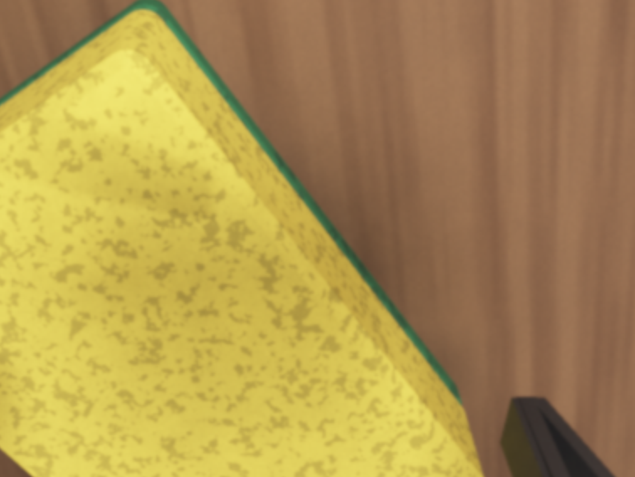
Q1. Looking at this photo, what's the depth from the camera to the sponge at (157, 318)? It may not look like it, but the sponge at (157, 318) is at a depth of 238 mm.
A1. 238 mm

